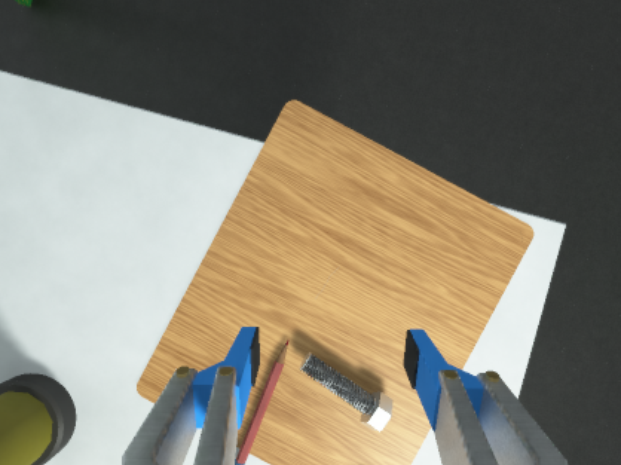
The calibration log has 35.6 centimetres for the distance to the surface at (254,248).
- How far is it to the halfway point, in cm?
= 17.8
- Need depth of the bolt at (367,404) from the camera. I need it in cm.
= 32.9
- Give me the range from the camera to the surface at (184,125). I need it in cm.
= 35.9
